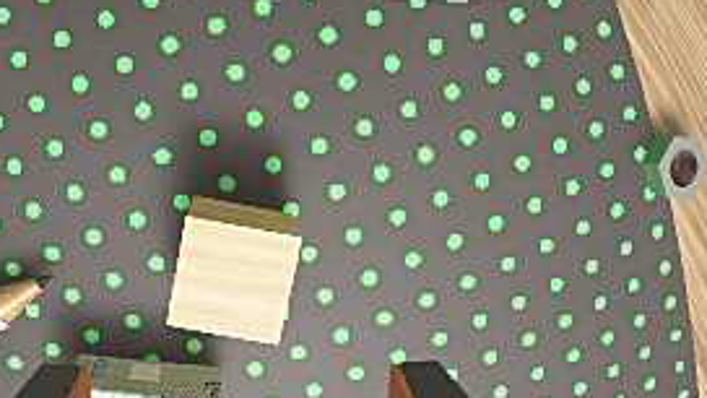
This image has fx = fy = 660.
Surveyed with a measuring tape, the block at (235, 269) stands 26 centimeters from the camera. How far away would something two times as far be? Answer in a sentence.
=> Going by the figure you gave, it's 52 centimeters.
